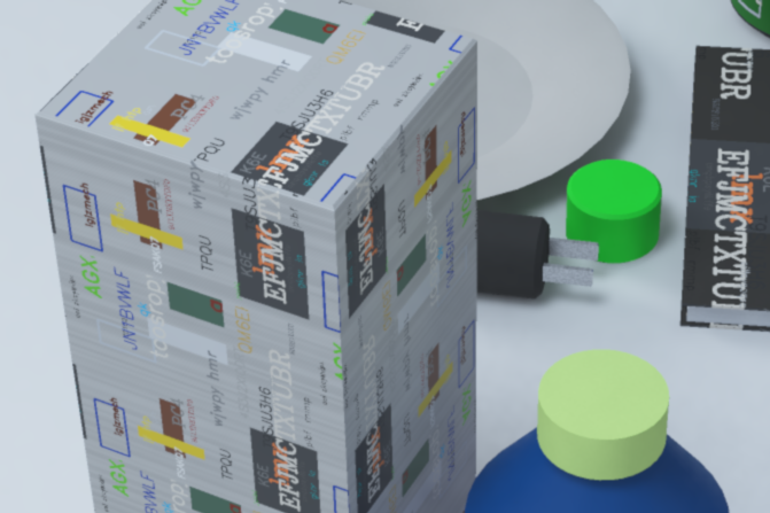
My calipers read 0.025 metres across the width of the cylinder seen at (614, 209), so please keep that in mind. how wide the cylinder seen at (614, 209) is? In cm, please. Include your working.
Real size ≈ 2.5 cm (as stated)
No estimate is needed, so the answer is 2.5 cm.
